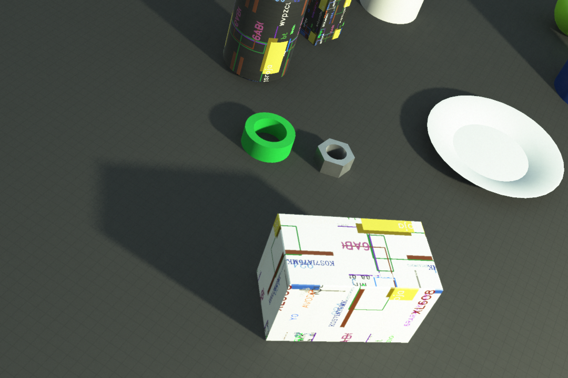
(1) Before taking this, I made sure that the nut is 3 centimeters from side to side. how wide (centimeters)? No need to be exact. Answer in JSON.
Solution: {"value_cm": 3}
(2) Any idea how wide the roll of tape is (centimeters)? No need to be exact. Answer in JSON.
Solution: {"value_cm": 4}
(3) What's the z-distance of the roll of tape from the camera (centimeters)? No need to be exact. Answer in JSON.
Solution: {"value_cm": 59}
